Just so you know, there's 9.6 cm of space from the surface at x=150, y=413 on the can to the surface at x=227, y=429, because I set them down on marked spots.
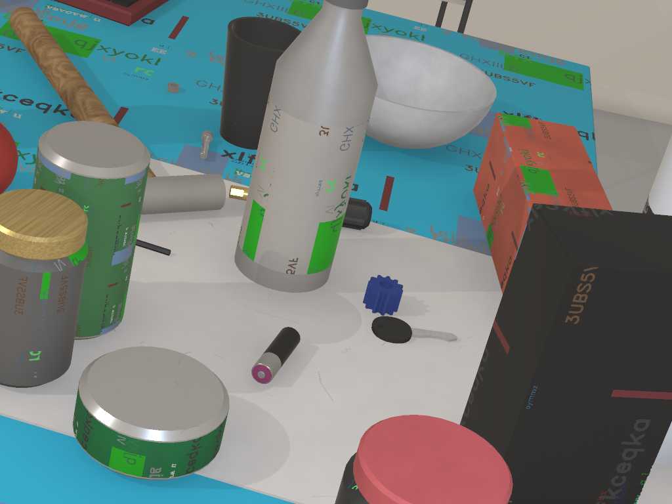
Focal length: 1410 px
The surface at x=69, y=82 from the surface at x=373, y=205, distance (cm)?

34.9 cm

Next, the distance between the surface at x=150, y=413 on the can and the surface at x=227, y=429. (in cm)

You said it's 9.6 cm.

